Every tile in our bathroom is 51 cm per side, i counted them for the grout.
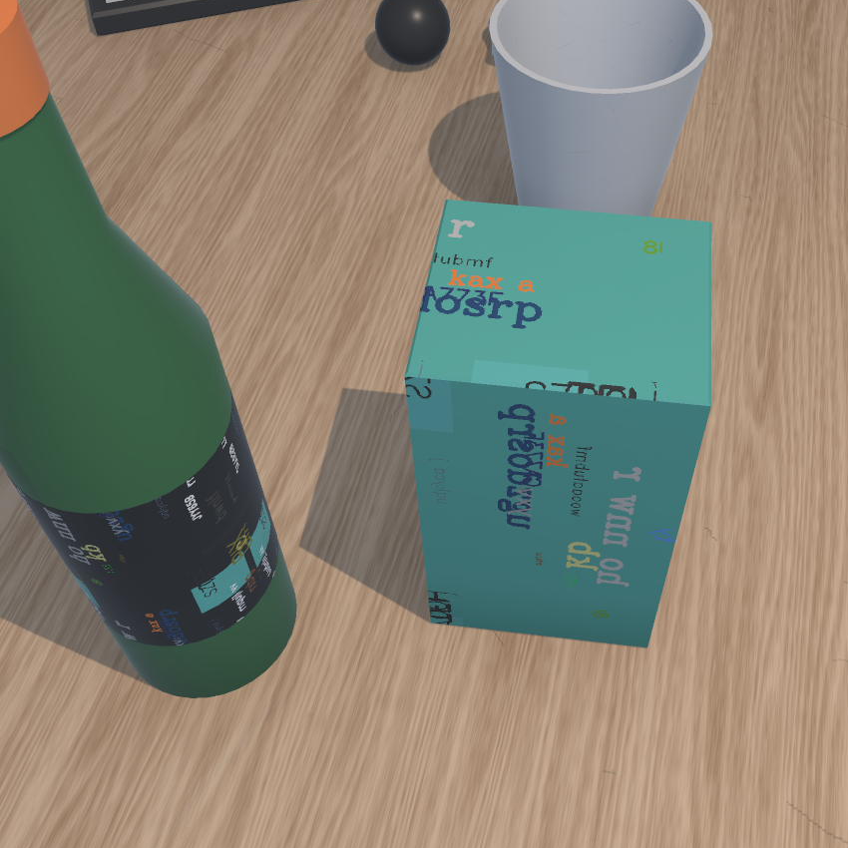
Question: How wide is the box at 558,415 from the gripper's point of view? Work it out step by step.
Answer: Distance from the camera ≈ 26.7 cm
Edge pixels: (408, 411), (702, 436)
Apparent size = √((702 - 408)² + (436 - 411)²) = 295 px
Focal length ≈ 1050 px
True size = distance from the camera × apparent size / focal length = 26.7 × 295 / 1050 = 7.5 cm
